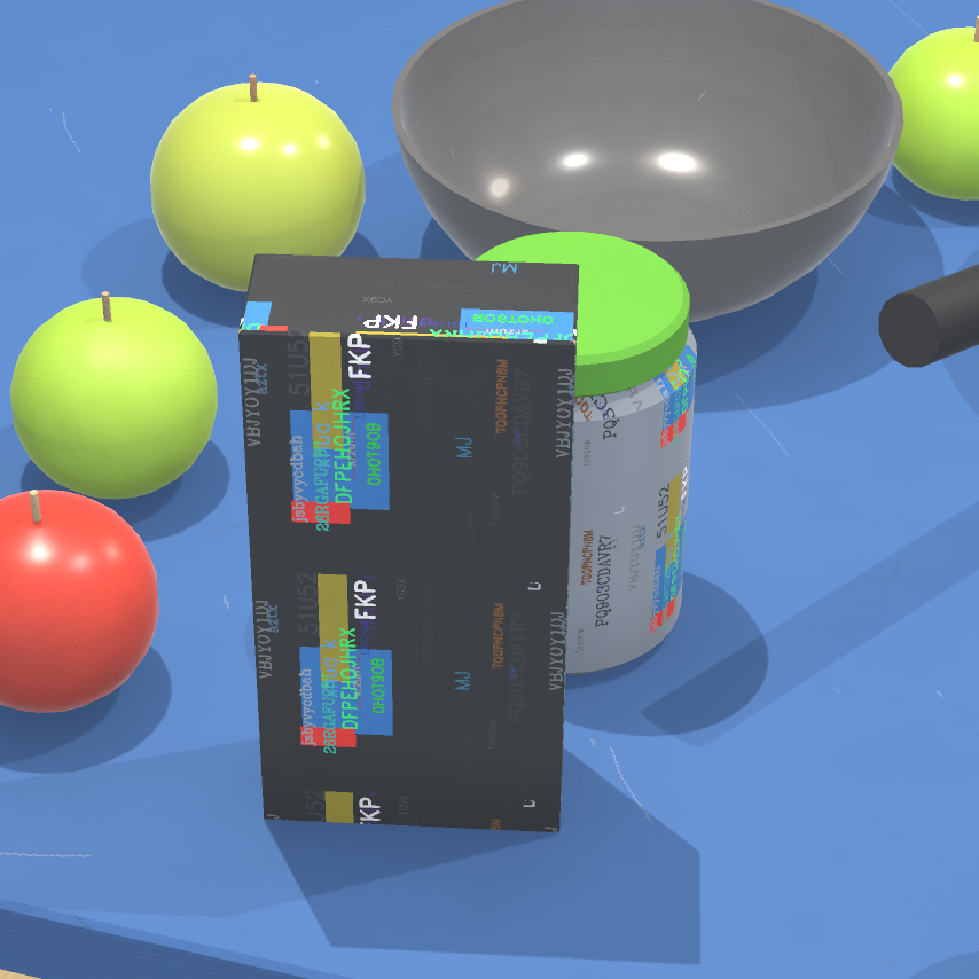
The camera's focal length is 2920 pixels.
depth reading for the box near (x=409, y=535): 79.7 centimeters
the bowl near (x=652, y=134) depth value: 114.4 centimeters
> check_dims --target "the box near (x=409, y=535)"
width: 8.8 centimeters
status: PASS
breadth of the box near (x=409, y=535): 8.8 centimeters
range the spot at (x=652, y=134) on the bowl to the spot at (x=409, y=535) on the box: 39.3 centimeters
